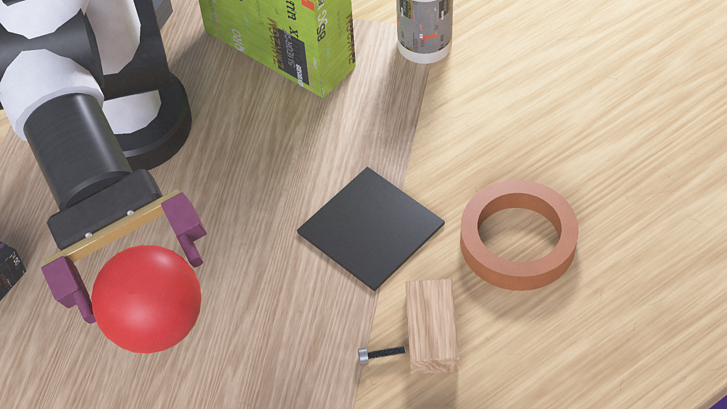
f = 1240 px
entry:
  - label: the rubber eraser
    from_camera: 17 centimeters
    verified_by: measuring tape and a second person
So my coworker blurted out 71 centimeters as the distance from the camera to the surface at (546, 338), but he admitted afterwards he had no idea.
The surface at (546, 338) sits 109 centimeters from the camera.
